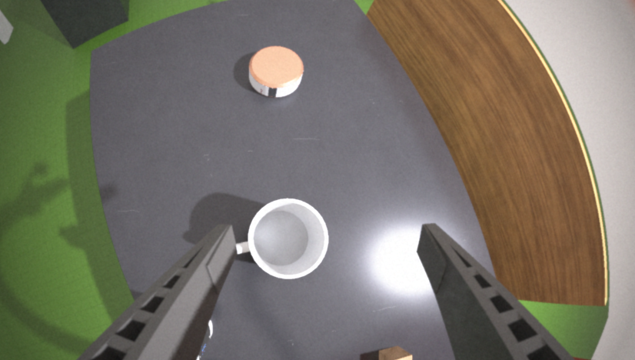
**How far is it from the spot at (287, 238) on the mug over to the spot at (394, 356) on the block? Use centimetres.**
24.4

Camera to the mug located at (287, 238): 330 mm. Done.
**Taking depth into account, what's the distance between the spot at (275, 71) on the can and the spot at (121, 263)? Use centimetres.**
36.4

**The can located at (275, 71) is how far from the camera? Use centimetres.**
34.9

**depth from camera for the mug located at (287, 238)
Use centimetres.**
33

